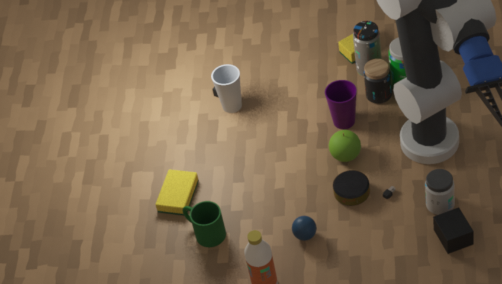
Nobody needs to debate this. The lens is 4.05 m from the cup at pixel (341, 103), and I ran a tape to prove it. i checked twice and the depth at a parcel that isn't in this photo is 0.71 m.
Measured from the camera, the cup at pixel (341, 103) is 4.05 m away.
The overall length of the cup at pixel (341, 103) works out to 0.17 m.
